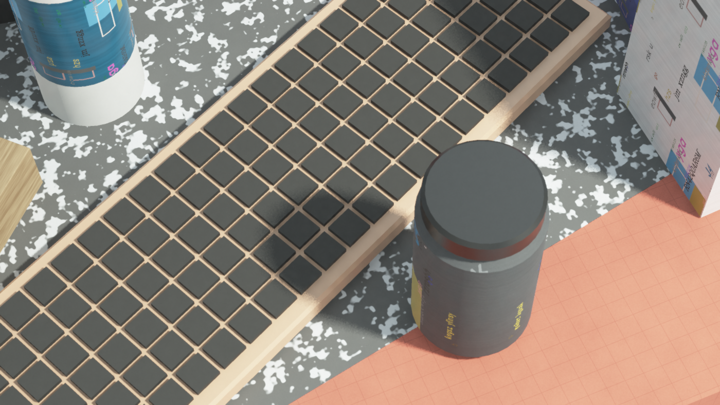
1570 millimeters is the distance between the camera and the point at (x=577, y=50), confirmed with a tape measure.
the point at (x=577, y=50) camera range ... 1570 millimeters.
